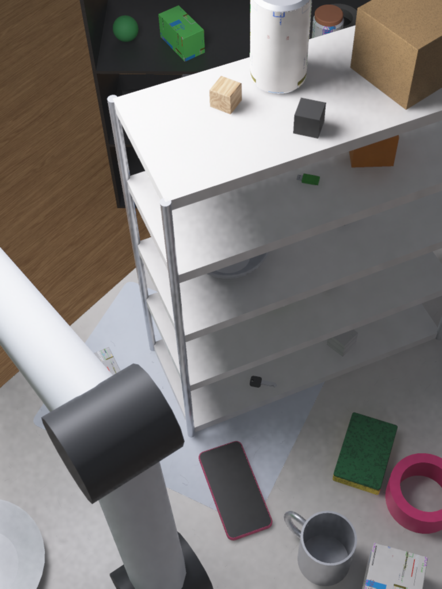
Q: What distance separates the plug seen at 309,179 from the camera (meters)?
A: The plug seen at 309,179 has a depth from the camera of 1.13m.
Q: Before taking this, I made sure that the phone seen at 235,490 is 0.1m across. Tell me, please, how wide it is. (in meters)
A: In reality, the phone seen at 235,490 is 0.1m wide.
